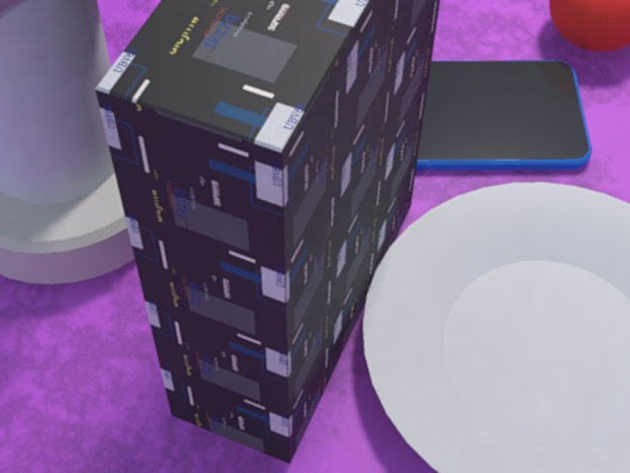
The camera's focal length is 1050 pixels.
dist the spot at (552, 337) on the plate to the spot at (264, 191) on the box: 0.241 m
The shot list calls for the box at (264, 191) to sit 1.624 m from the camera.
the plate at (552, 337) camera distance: 0.504 m
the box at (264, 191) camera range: 0.31 m
